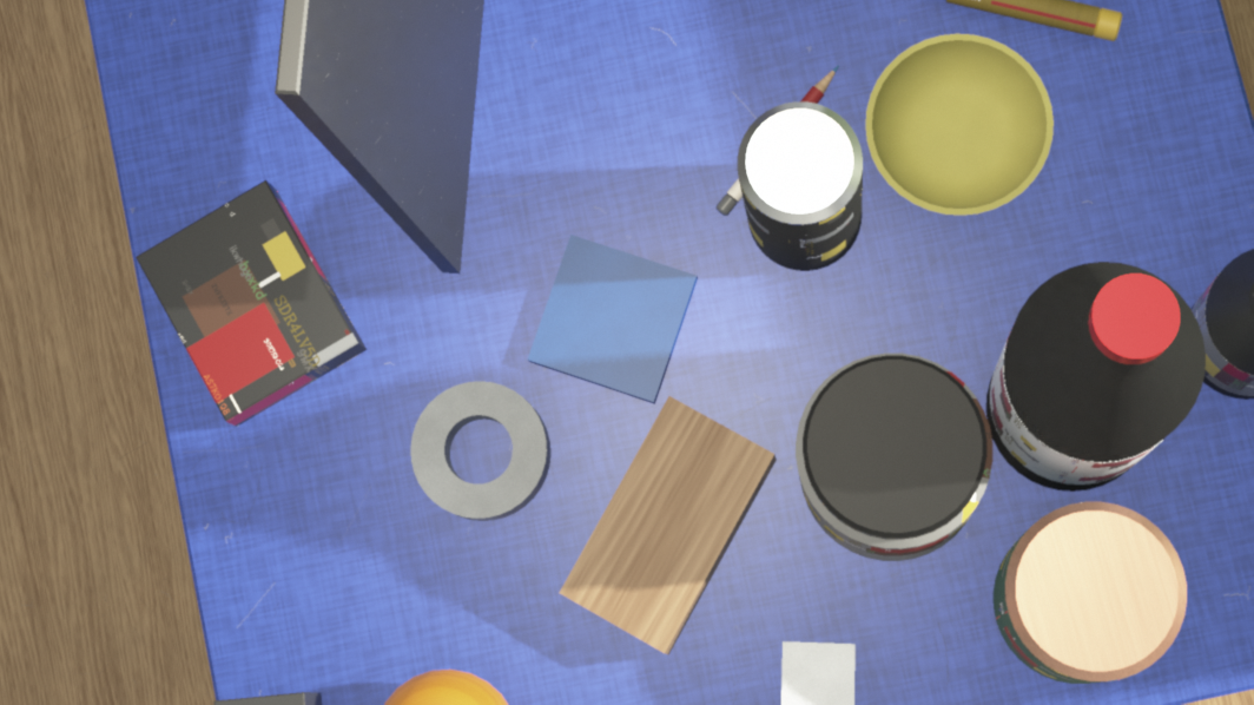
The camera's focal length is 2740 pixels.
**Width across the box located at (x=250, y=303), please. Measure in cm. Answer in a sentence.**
I'd put it at 7.3cm.

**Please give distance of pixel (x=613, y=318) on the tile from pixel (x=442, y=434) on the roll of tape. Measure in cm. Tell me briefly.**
Straight line: 9.6cm.

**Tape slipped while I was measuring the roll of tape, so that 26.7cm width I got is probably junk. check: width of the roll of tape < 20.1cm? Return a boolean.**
true

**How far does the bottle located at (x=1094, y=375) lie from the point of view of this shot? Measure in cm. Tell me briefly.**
102.3cm, roughly.

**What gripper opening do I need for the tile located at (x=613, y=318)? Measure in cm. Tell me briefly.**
About 6.3cm.

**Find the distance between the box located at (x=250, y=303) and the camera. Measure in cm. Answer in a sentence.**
It's roughly 128.6cm from the lens.

